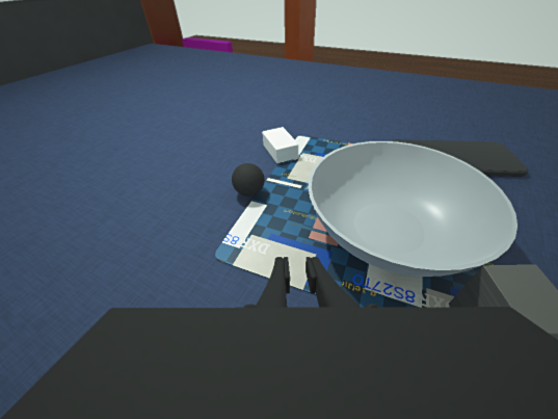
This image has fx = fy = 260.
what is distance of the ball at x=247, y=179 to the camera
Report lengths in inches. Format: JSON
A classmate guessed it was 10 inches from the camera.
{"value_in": 12}
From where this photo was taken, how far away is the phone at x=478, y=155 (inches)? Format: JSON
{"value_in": 14}
